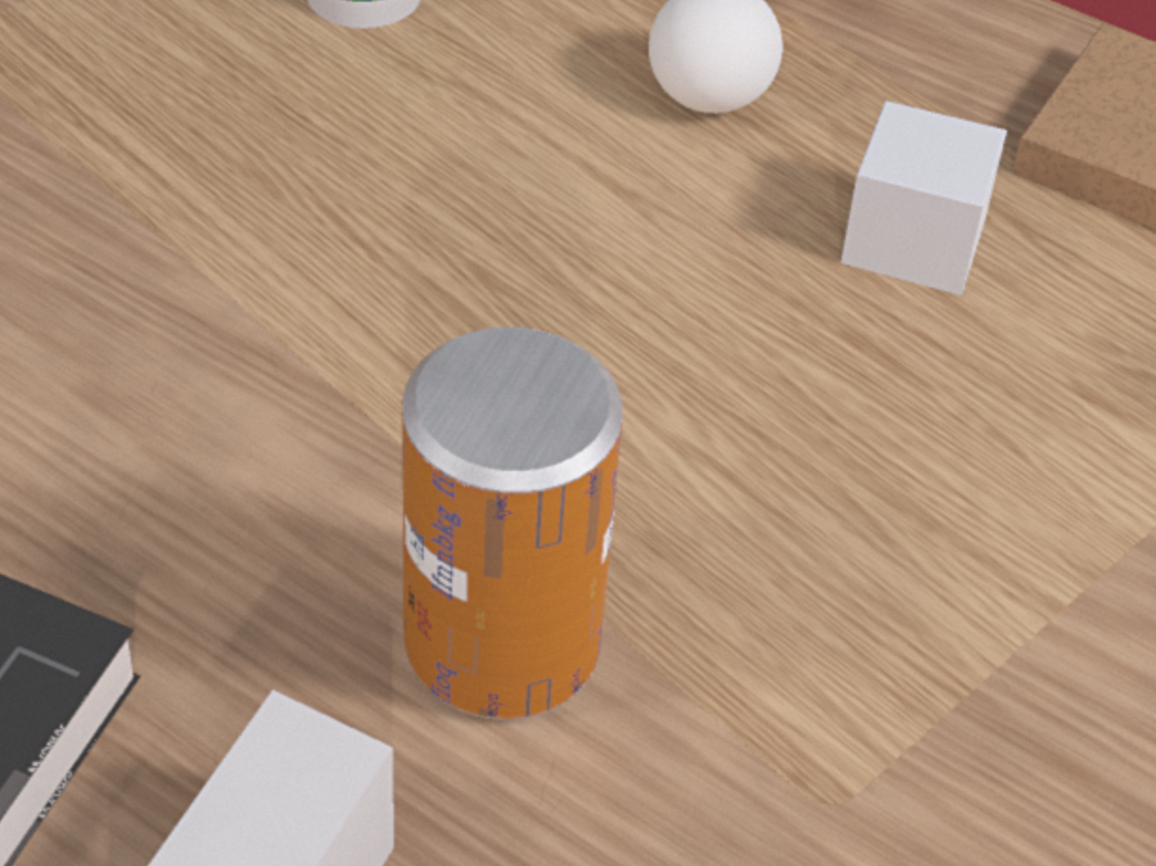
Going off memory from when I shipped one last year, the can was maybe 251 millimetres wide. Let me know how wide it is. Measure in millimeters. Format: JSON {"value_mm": 63}
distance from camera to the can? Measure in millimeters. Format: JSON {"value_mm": 614}
